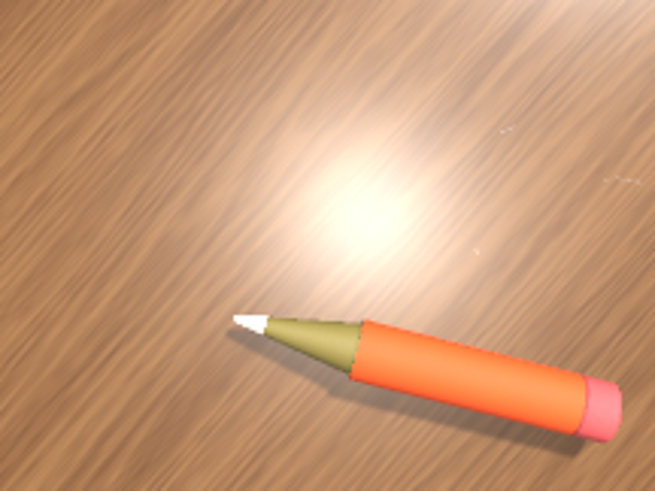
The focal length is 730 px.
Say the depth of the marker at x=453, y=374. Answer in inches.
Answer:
7.8
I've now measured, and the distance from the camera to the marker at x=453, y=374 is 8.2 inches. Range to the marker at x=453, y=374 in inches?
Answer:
8.2
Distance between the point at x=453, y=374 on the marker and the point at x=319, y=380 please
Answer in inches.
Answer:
1.7
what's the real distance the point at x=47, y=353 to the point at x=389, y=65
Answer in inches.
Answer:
5.4
